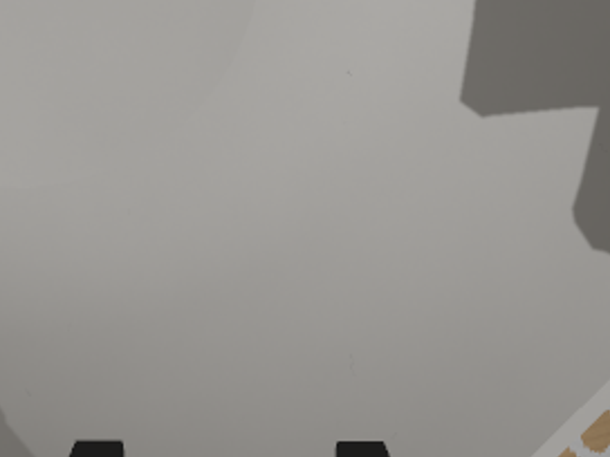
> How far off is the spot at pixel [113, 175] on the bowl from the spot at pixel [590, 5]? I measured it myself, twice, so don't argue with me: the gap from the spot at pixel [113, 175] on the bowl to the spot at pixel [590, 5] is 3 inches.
3 inches.
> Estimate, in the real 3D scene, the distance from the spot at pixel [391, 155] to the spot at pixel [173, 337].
1.8 inches.
